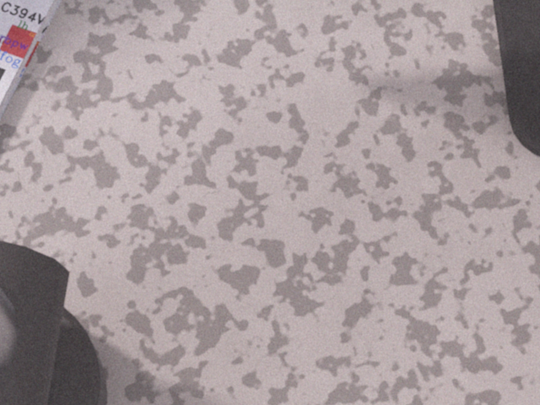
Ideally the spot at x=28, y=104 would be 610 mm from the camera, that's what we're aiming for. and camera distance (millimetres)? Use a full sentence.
Seen from the camera, the spot at x=28, y=104 lies at a depth of 785 mm.

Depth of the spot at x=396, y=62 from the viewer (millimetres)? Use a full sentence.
Relative to the camera, the spot at x=396, y=62 sits at a depth of 790 mm.

